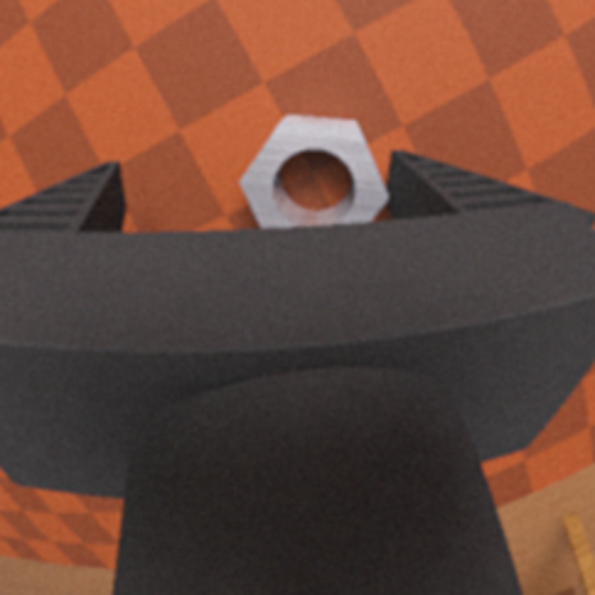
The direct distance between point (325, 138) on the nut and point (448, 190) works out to 40 mm.
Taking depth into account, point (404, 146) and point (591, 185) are 75 mm apart.
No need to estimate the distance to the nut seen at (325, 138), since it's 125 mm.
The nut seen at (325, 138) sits 125 mm from the camera.
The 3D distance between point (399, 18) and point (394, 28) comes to 4 mm.
